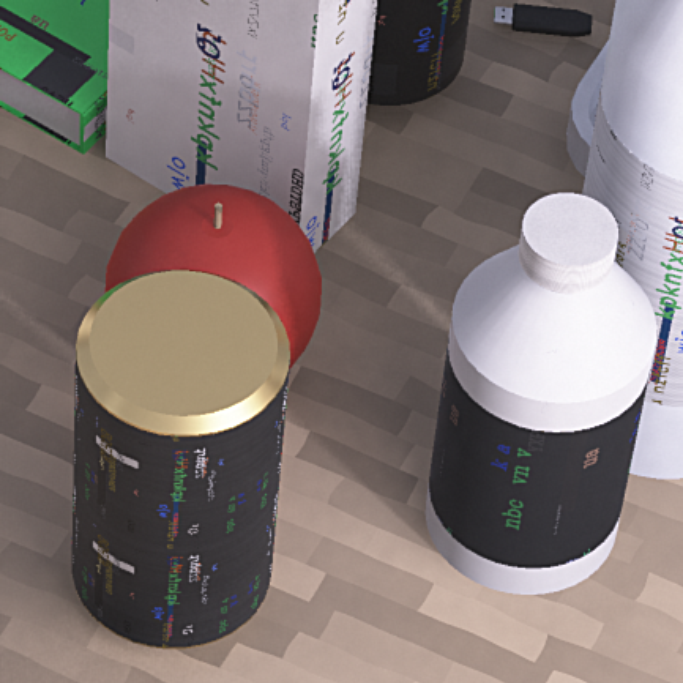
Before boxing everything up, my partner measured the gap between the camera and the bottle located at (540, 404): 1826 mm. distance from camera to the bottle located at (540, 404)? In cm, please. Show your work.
Depth ≈ 182.6 cm (as stated)
There's nothing to calculate: the depth is 182.6 cm.
